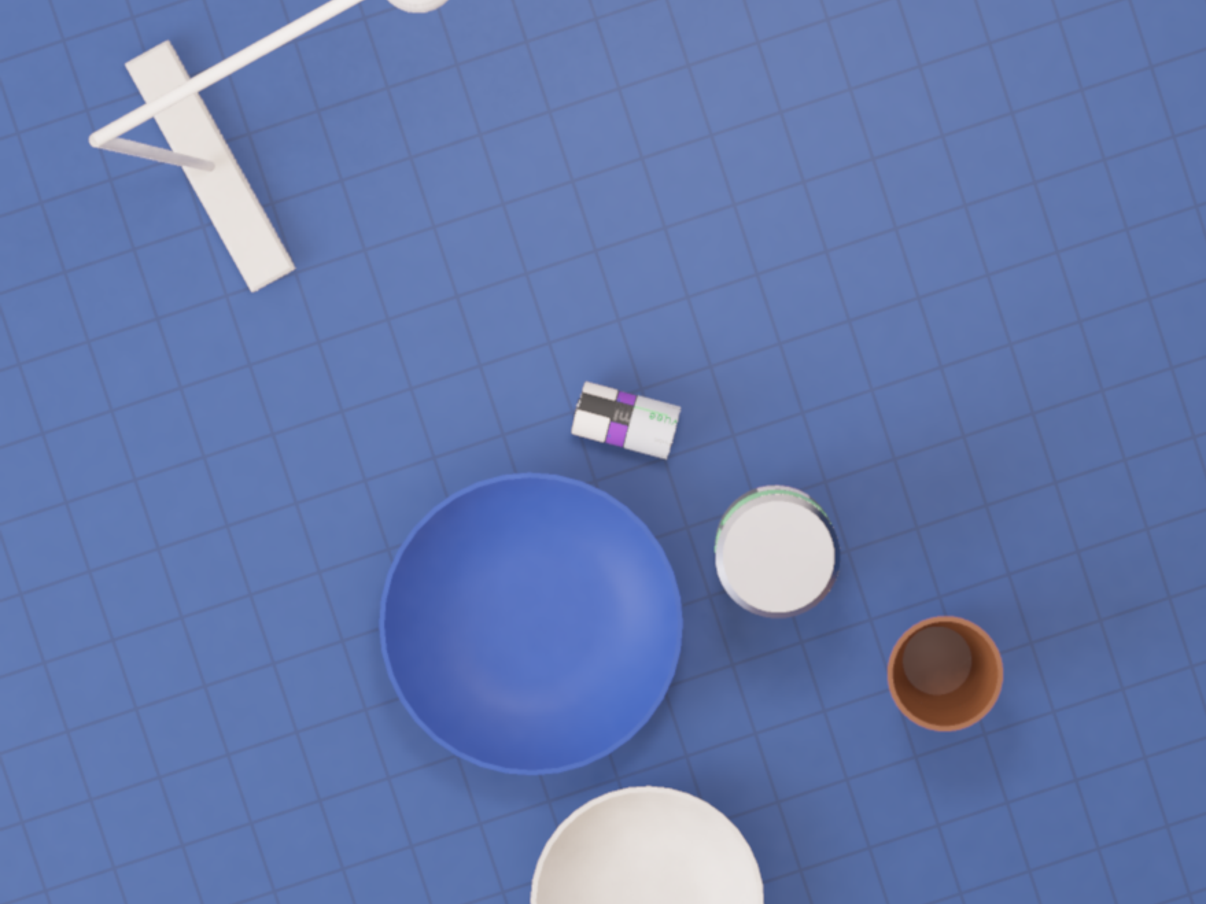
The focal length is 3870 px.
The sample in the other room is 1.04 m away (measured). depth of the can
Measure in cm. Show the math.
True span ≈ 7.3 cm
Endpoints: (716, 555), (839, 548)
Span in pixels = √((839 − 716)² + (555 − 548)²) = 123 px
Distance from the camera = focal length × true span / span in pixels = 3870 × 7.3 / 123 = 229.7 cm
